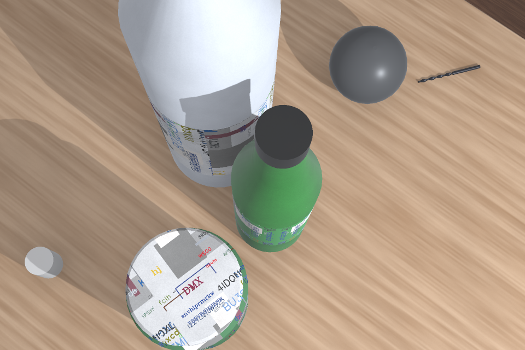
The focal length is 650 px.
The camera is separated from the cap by 0.516 metres.
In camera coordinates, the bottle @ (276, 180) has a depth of 0.371 metres.
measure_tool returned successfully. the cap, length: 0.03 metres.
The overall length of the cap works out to 0.03 metres.
